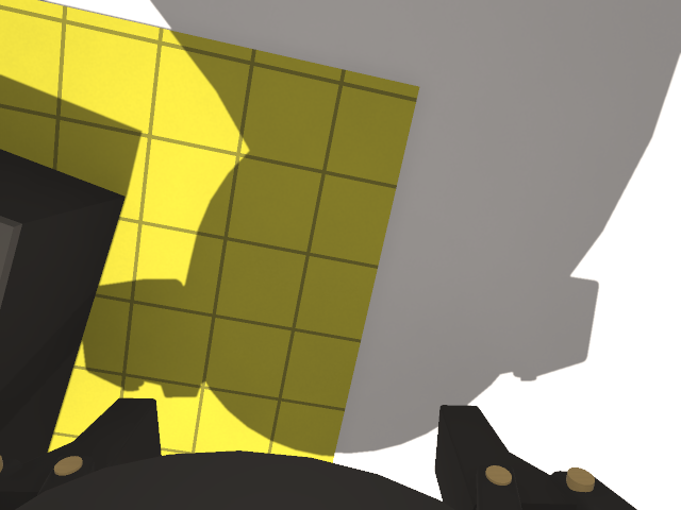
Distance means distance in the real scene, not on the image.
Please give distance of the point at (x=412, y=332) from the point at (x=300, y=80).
~7.7 centimeters
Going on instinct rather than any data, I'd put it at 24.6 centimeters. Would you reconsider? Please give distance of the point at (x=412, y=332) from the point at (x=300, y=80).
~7.7 centimeters
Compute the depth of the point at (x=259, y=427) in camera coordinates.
~14.1 centimeters
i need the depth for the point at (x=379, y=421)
~14.3 centimeters
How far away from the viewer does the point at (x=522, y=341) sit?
~13.9 centimeters
